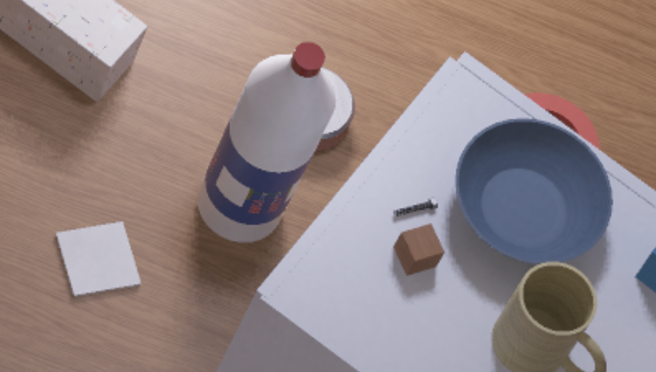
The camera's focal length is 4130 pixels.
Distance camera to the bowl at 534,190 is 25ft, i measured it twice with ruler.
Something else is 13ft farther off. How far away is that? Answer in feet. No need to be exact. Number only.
38

